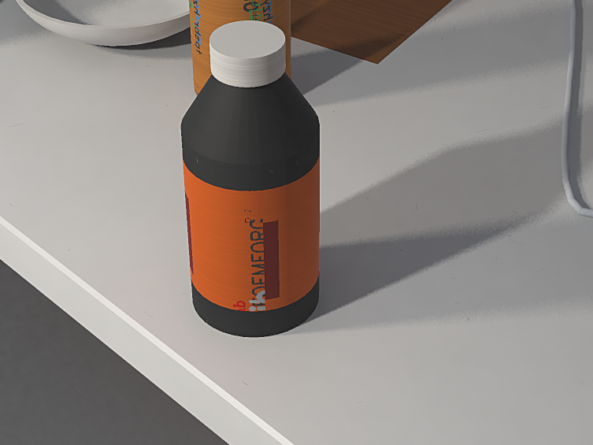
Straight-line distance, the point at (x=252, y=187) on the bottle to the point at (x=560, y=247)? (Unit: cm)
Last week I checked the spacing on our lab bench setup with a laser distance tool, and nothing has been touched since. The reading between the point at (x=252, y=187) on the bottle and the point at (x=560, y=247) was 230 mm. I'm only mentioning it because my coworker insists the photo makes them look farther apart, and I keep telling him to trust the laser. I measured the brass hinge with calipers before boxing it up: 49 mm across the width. 23 cm
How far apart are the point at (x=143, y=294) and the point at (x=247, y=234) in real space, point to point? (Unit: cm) 10.7 cm
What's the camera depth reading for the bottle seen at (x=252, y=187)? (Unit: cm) 75.6 cm
